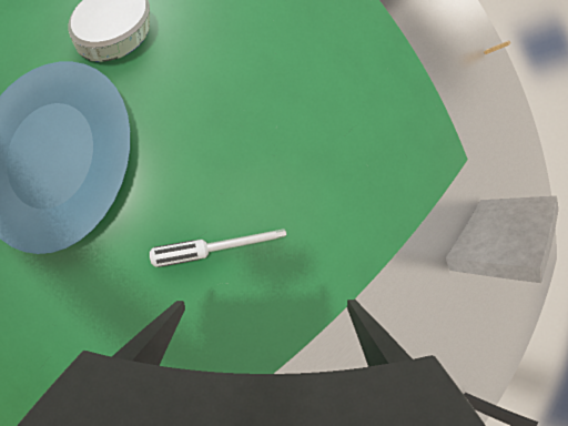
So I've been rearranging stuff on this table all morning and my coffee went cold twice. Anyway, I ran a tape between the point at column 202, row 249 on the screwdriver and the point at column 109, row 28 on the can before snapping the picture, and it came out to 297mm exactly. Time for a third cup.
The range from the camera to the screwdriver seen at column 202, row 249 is 294mm.
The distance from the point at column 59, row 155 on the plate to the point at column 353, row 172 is 411mm.
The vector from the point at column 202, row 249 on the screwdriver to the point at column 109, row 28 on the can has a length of 297mm.
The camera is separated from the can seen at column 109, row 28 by 223mm.
